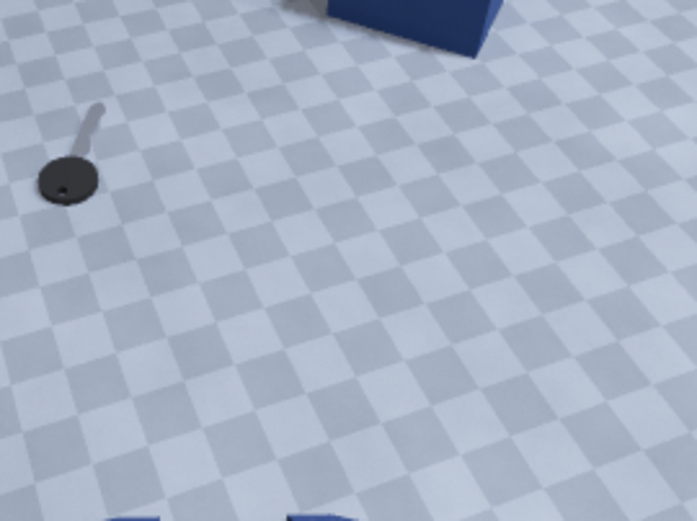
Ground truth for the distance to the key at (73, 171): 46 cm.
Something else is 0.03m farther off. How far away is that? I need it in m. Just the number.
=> 0.49
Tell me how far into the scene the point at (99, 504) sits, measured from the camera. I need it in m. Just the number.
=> 0.363
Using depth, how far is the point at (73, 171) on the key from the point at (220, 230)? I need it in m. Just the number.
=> 0.082
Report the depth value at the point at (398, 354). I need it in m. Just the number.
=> 0.421
